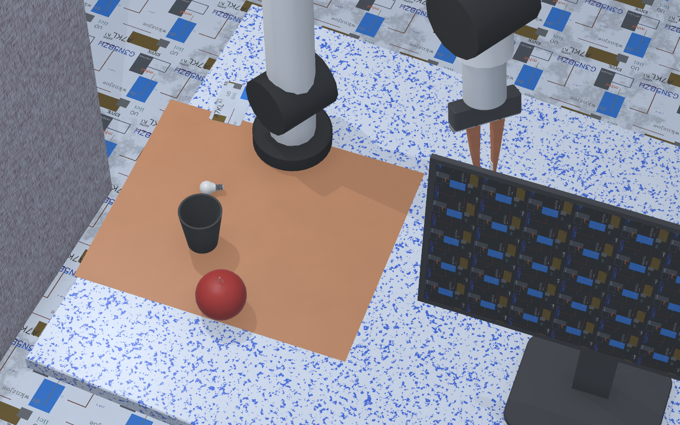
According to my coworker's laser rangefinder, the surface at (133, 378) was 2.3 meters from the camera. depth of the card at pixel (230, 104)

The depth is 2.58 meters.

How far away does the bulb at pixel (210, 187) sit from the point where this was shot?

The depth is 2.47 meters.

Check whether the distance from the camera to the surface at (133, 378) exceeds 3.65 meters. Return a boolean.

false

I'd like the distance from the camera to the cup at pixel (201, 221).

The depth is 2.43 meters.

